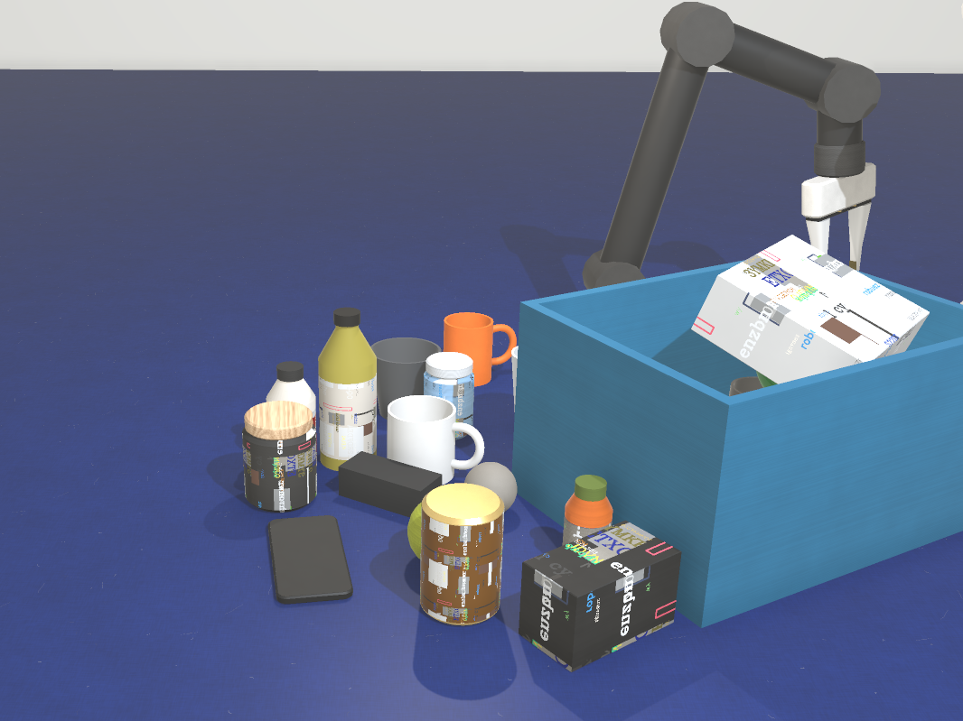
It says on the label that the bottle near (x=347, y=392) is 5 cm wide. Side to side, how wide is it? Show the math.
Real size = 5.0 cm (given)
Answer: 5.0 cm
